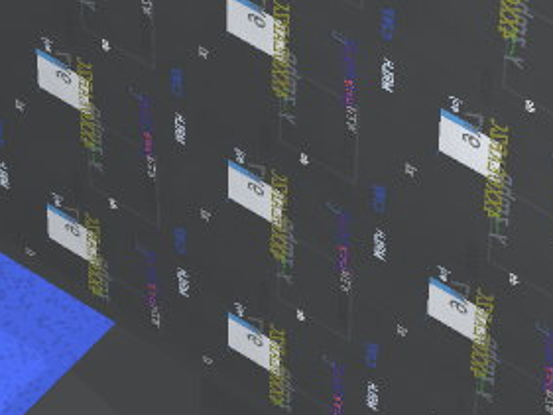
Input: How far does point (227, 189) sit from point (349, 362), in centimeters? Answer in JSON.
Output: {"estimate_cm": 8}
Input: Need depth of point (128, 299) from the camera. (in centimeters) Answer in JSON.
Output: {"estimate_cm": 134}
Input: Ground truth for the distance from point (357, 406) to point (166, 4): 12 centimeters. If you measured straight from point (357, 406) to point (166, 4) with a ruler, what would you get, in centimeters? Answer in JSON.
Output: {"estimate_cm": 12}
